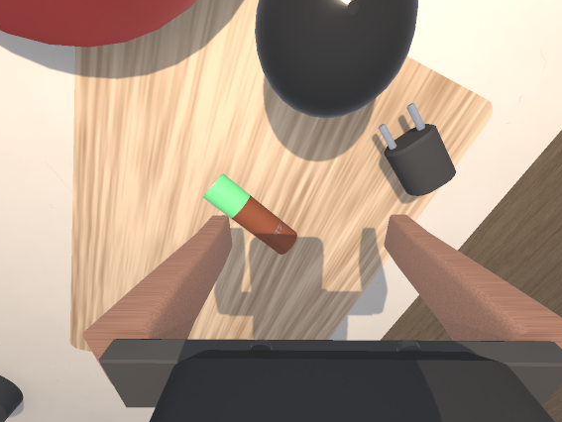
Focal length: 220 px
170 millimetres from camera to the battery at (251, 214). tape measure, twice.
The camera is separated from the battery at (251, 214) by 170 millimetres.
